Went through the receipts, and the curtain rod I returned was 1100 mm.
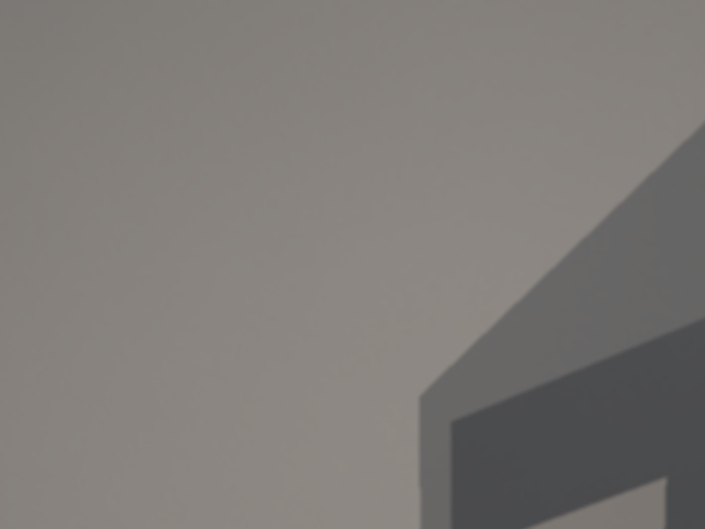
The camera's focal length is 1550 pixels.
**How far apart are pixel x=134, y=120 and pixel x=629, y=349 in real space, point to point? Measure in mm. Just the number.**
48

